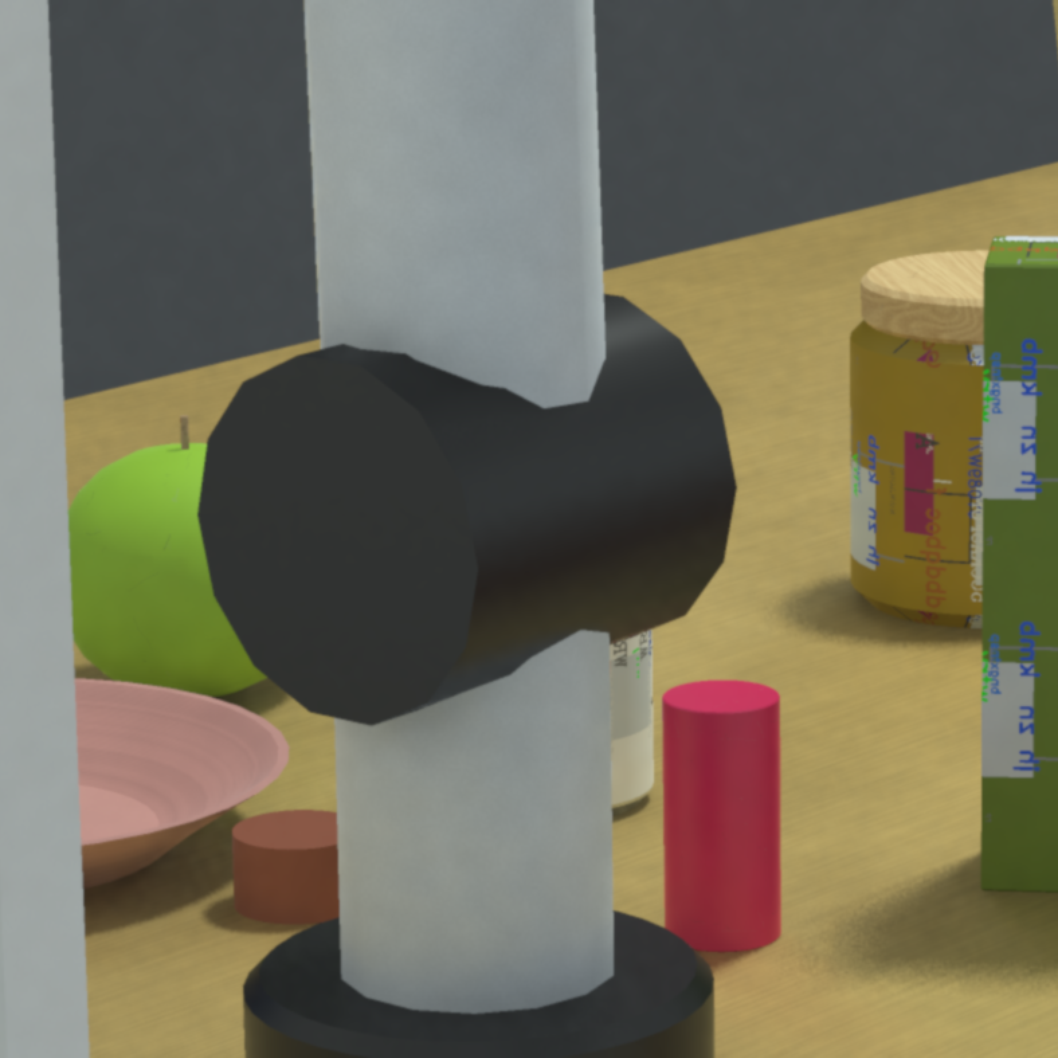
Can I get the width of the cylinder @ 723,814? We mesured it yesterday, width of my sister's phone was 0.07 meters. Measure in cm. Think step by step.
Depth ≈ 138.6 cm
Endpoints: (663, 816), (780, 815)
Size in pixels = √((780 − 663)² + (816 − 815)²) = 117 px
Focal length ≈ 5310 px
Physical size = depth × size in pixels ÷ focal length = 138.6 × 117 ÷ 5310 = 3.1 cm
